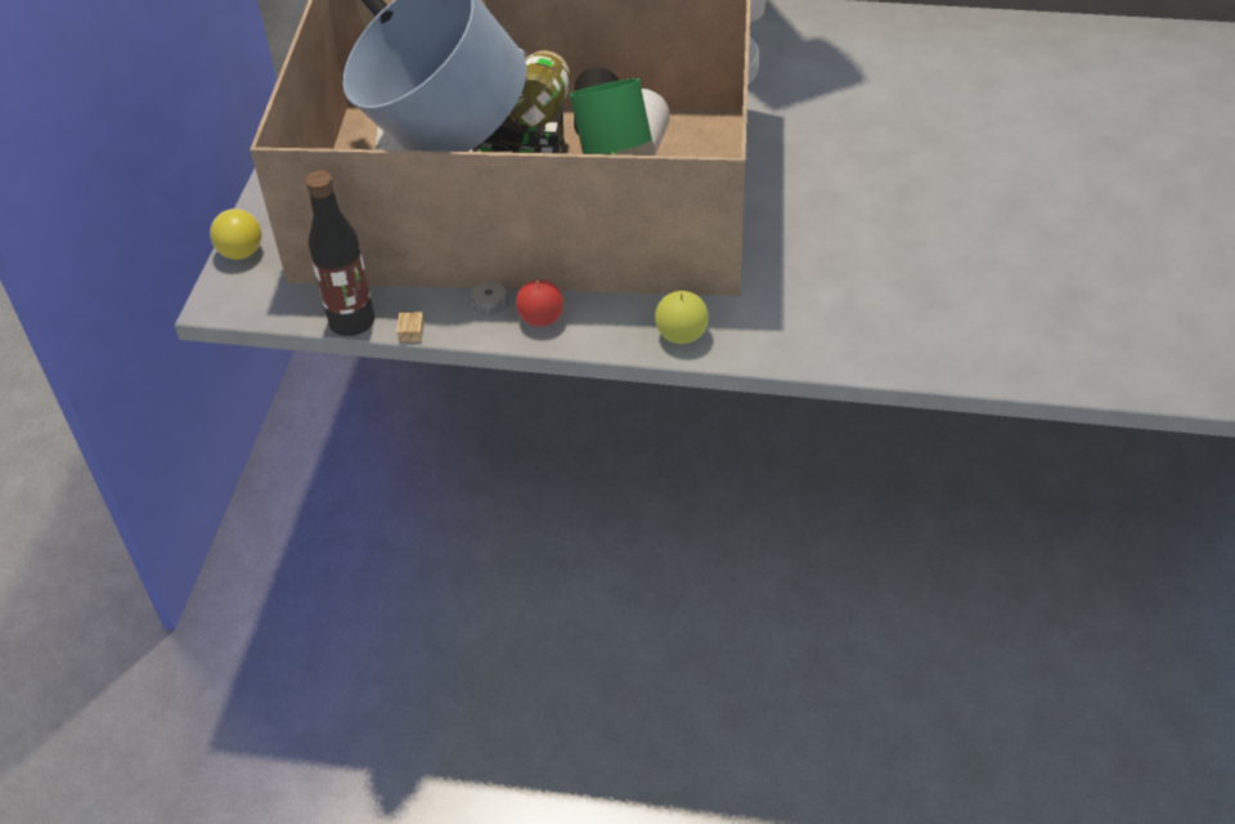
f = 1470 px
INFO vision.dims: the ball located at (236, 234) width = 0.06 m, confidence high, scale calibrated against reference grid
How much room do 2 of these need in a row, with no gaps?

0.12 m

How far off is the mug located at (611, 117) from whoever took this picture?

roughly 1.73 m

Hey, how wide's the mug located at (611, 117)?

roughly 0.08 m

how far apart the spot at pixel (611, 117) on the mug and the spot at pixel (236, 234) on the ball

roughly 0.5 m

